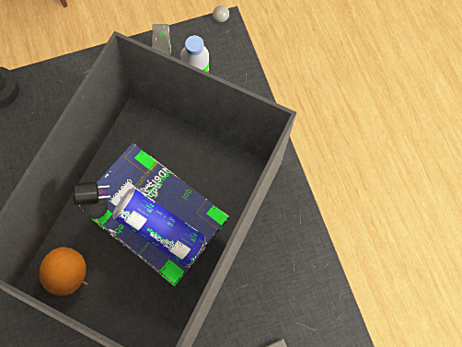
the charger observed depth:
99.9 centimetres
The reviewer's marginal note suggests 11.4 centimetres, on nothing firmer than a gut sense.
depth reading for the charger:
99.9 centimetres
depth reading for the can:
97.1 centimetres
